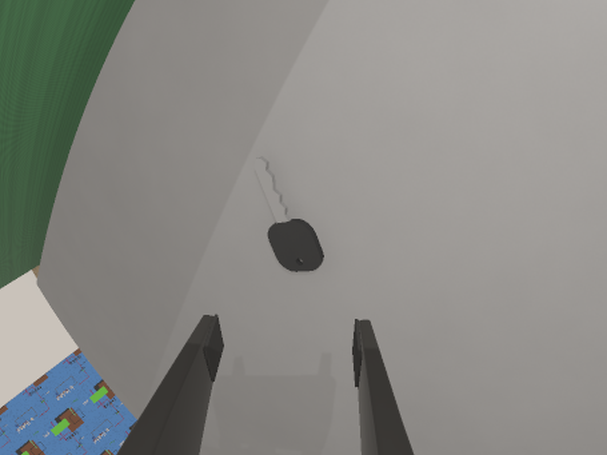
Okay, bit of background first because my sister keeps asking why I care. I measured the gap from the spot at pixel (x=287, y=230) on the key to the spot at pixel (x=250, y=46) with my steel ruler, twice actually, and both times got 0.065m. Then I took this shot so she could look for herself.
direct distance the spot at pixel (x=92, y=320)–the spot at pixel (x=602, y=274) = 0.404m
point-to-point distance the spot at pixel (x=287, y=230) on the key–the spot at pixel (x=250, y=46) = 0.065m
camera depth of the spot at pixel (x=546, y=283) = 0.097m
